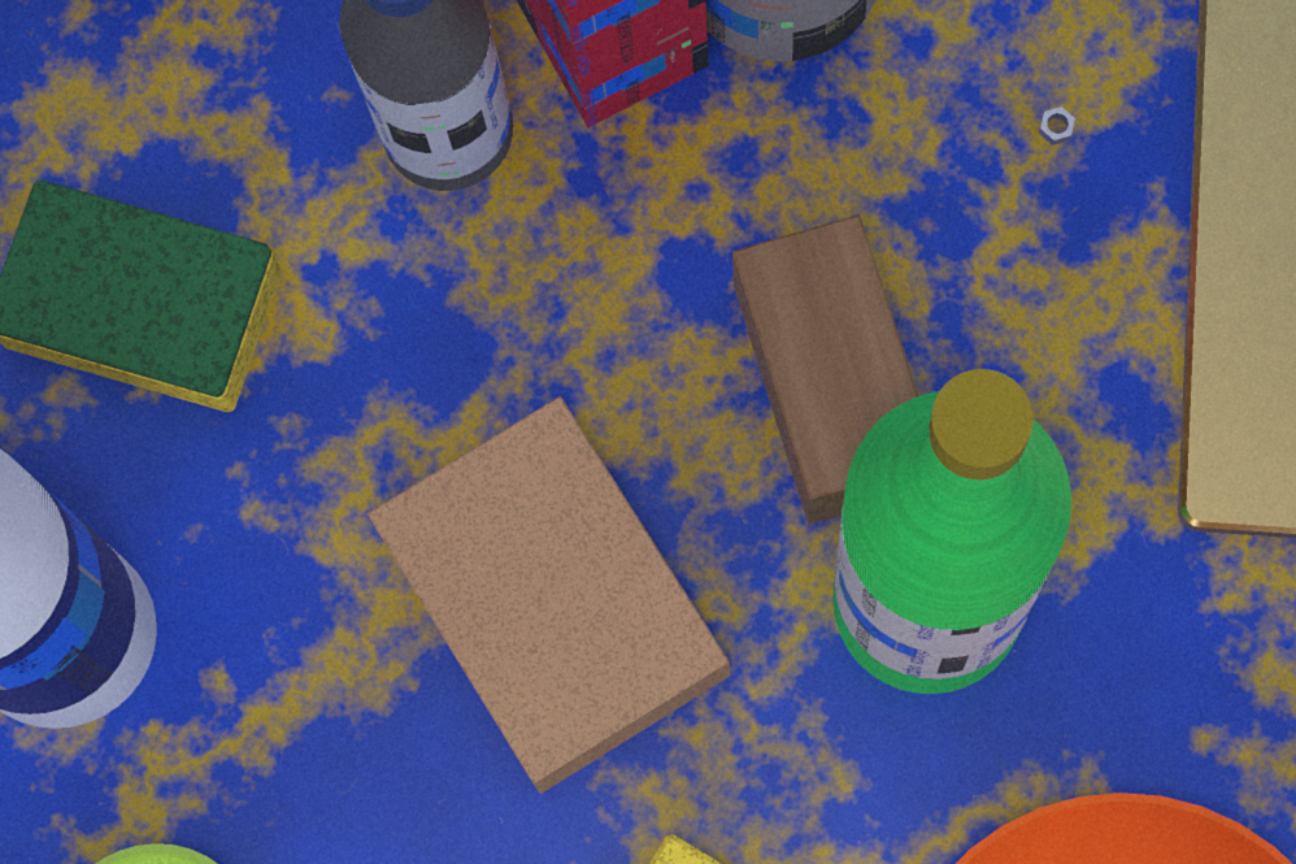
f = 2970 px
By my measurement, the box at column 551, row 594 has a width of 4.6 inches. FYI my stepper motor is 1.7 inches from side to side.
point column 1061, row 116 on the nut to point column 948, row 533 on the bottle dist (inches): 16.8
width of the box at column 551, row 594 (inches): 4.6
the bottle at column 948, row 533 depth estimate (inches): 50.2
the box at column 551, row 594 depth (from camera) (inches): 60.2
